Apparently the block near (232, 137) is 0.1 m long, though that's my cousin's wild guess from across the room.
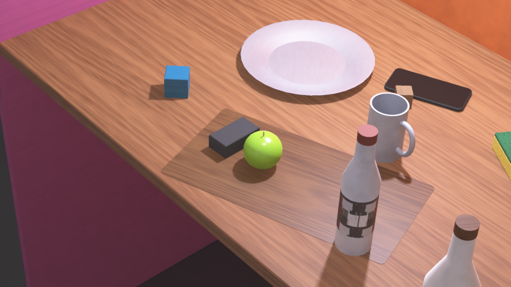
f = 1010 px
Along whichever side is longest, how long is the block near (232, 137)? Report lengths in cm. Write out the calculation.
Distance ≈ 180.2 cm
Opposite edges: (212, 149), (256, 125)
Size in the image = √((256 - 212)² + (149 - 125)²) = 50 px
True size = distance × size in the image / focal length = 180.2 × 50 / 1010 = 8.9 cm
